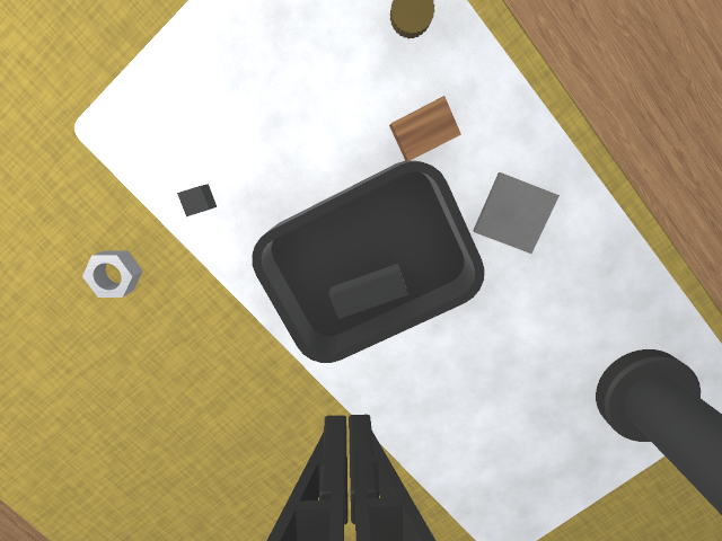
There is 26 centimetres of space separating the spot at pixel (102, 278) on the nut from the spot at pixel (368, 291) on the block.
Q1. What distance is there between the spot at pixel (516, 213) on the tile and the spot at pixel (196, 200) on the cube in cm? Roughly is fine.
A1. 29

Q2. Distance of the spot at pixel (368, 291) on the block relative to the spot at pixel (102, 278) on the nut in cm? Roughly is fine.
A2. 26

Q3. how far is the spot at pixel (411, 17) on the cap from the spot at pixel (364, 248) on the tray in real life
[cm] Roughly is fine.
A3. 20

